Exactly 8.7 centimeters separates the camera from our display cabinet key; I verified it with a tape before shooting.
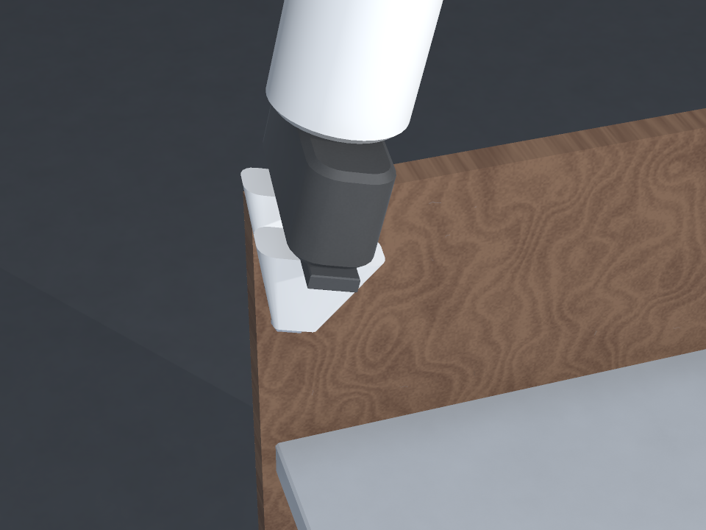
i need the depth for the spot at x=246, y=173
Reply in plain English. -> It's 56.4 centimeters away.
